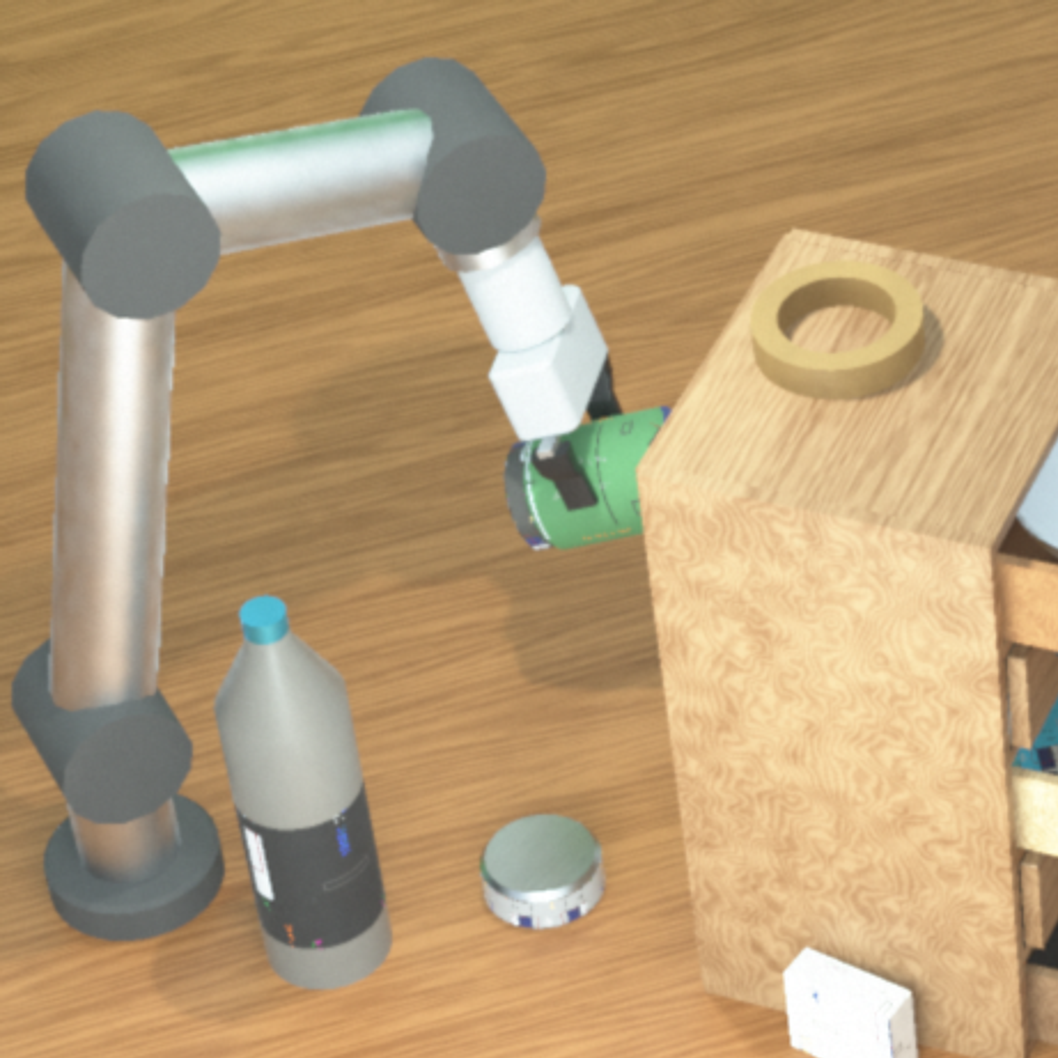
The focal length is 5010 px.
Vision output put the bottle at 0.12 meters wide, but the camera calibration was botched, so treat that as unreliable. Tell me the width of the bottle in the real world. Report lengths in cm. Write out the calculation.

Distance ≈ 333.0 cm
Edges: (235, 804), (361, 779)
Size in the image = sqrt((361 - 235)^2 + (804 - 779)^2) = 128 px
True size = distance * size in the image / focal length = 333.0 * 128 / 5010 = 8.5 cm
